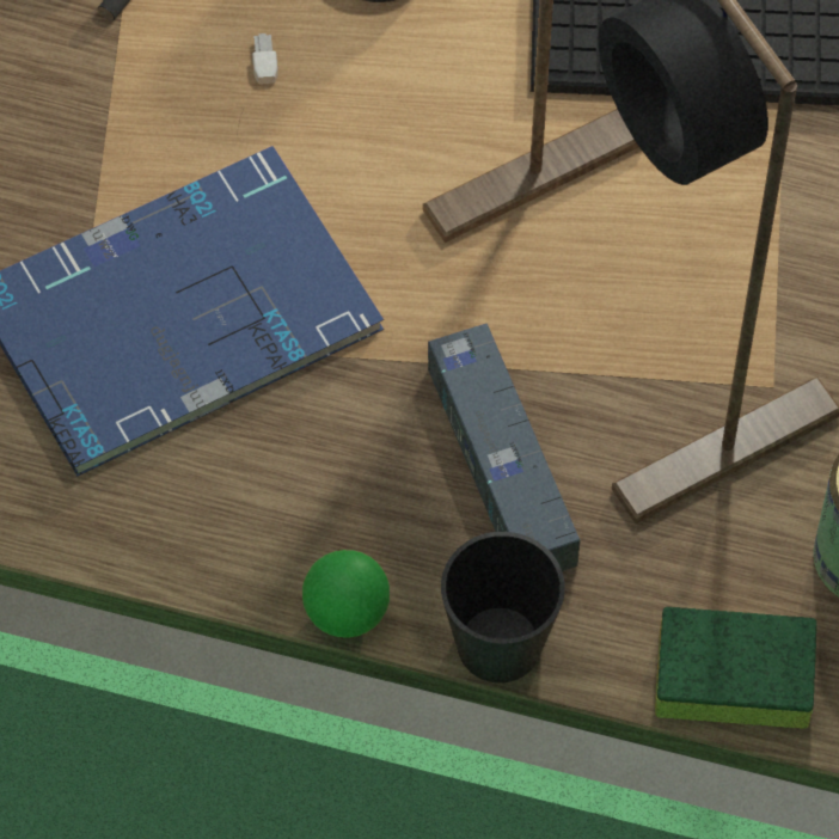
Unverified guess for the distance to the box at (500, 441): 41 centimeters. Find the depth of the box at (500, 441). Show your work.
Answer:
Actual size ≈ 4.7 cm
Edge pixels: (469, 467), (536, 439)
Size in pixels = √((536 - 469)² + (467 - 439)²) = 73 px
Focal length ≈ 3760 px
Distance from the camera = focal length × actual size / size in pixels = 3760 × 4.7 / 73 = 242.1 cm
